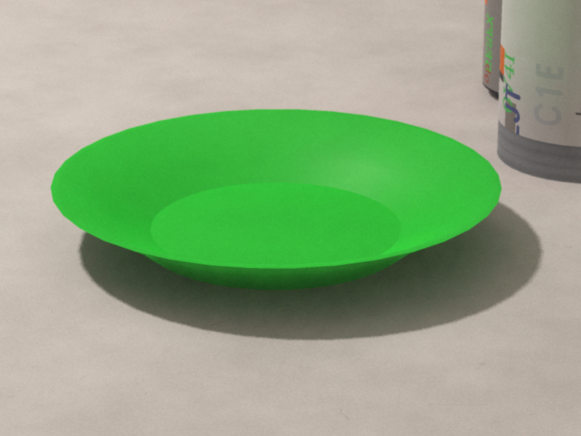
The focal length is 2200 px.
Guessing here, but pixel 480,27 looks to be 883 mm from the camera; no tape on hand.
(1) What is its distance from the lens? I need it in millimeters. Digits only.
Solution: 1046
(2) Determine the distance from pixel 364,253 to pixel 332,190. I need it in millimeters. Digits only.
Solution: 62
